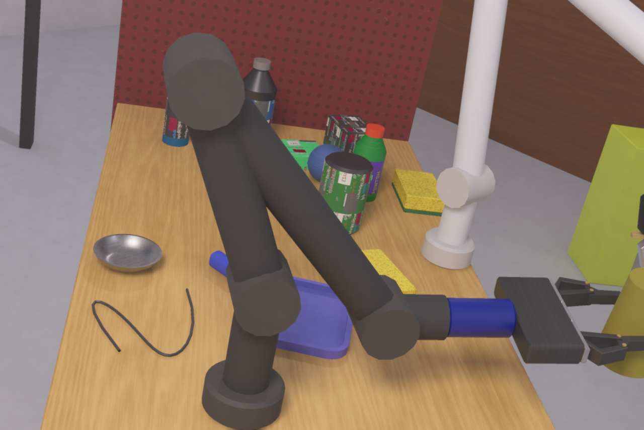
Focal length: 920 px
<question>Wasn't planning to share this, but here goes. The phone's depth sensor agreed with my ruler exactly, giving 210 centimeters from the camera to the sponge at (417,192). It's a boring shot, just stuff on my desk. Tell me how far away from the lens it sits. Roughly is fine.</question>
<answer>210 centimeters.</answer>
